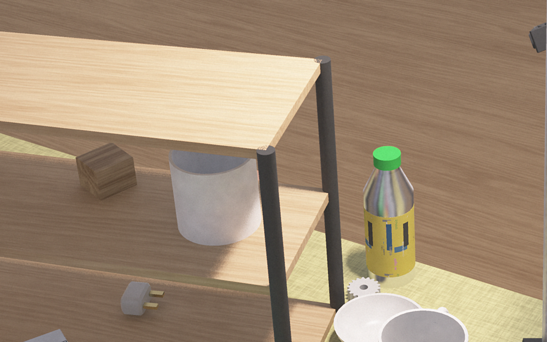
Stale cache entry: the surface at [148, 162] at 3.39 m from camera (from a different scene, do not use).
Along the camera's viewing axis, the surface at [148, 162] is 3.01 m out.
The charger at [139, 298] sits 1.5 m from the camera.
